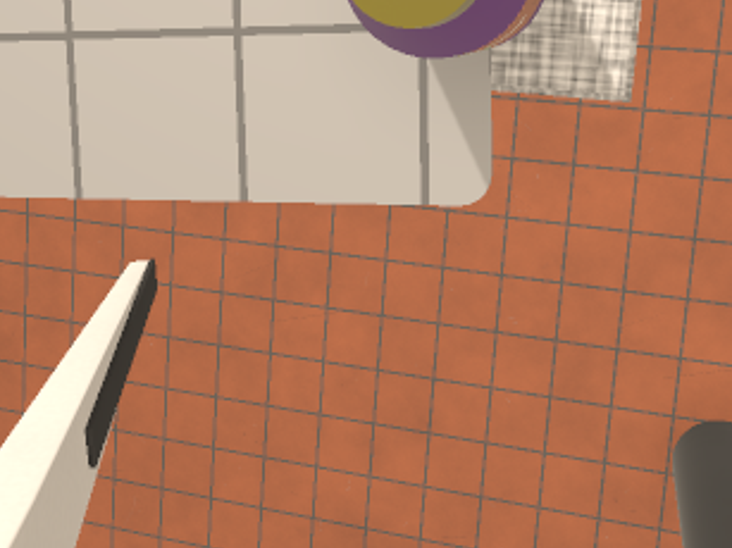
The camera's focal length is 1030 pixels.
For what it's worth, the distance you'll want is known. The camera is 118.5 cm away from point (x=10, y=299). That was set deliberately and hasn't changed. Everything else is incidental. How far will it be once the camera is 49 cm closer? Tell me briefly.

That comes to 69.5 cm.

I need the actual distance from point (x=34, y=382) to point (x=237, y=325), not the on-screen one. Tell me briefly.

I get 26.5 cm.

